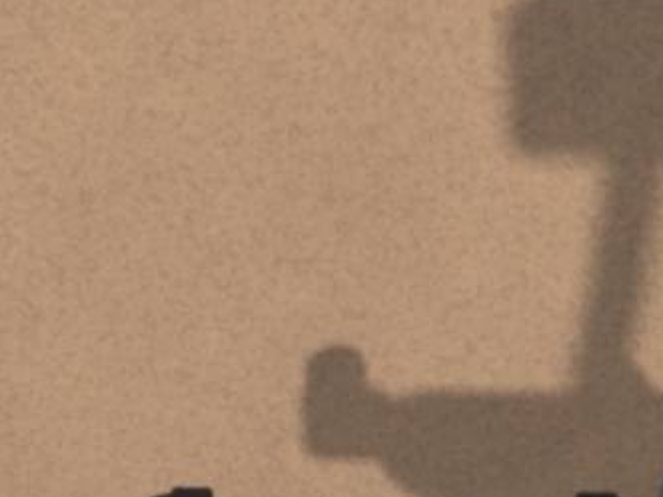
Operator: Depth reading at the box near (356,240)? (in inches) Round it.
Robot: The depth is 10 inches.
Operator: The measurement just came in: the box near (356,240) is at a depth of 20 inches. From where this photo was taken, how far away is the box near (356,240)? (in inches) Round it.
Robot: 20 inches, going by the figure you gave.
